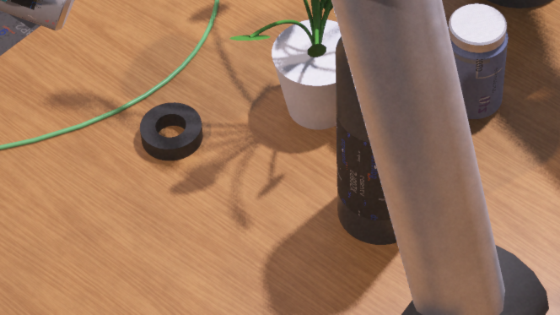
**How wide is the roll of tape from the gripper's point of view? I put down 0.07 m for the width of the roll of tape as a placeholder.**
0.06 m

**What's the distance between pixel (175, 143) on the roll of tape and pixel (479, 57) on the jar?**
0.33 m

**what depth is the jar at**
1.66 m

